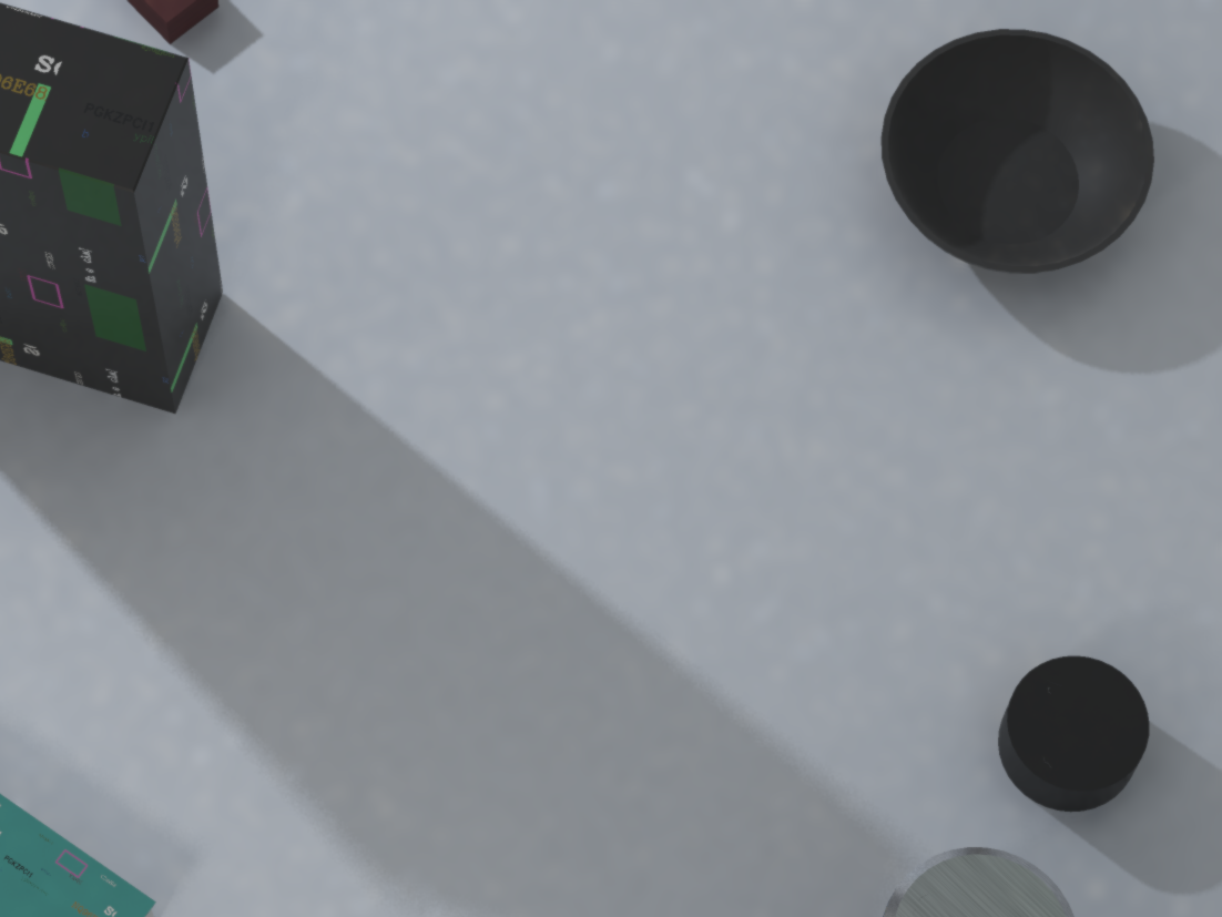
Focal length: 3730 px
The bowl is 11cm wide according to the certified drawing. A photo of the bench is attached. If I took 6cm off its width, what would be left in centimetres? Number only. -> 5
